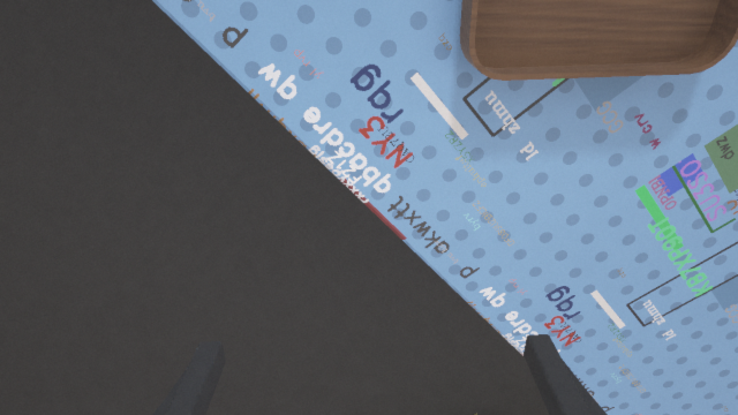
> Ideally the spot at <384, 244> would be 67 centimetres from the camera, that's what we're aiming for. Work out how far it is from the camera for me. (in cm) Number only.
122.5
